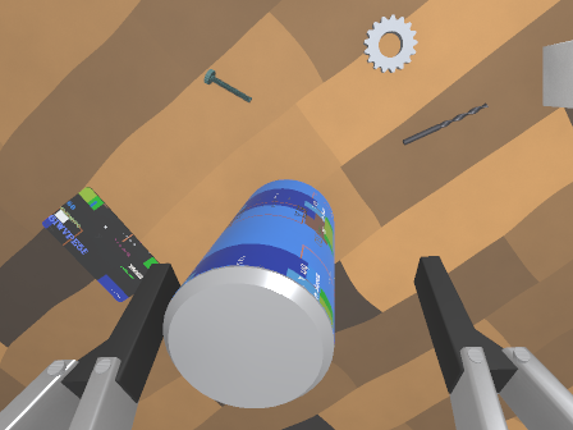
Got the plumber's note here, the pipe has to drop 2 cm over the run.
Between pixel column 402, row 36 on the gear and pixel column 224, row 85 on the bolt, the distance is 11 cm.
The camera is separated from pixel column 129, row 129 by 23 cm.
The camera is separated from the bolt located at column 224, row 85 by 20 cm.
